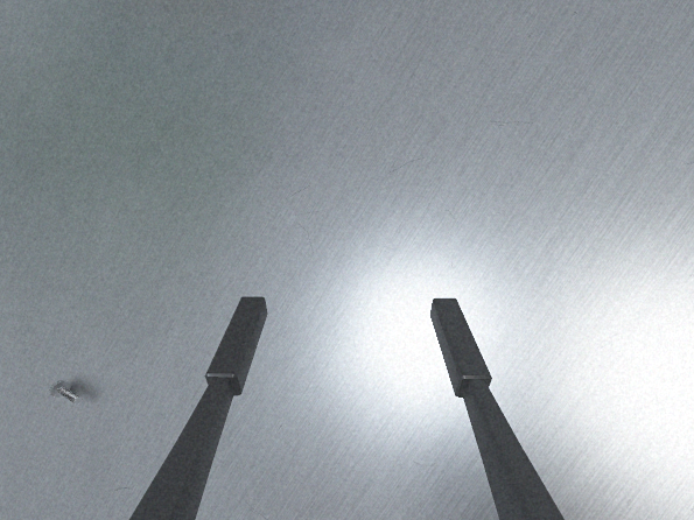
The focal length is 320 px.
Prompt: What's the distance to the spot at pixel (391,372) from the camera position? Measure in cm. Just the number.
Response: 11.5

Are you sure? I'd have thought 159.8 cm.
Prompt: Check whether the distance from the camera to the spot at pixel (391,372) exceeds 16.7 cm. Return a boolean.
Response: False

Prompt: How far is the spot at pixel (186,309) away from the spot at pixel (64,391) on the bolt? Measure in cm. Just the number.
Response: 10.3

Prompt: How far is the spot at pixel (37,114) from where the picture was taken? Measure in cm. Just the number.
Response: 30.9

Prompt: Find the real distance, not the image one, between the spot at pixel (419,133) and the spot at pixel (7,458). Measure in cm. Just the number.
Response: 33

